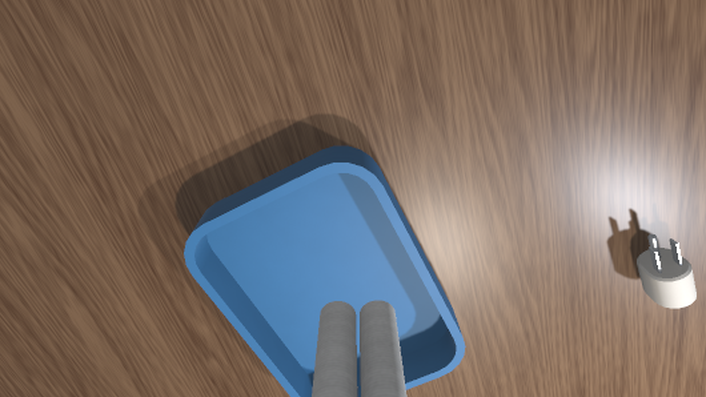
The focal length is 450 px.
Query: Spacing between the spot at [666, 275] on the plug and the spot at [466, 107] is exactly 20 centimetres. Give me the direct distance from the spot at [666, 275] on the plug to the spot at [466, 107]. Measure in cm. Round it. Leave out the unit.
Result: 20
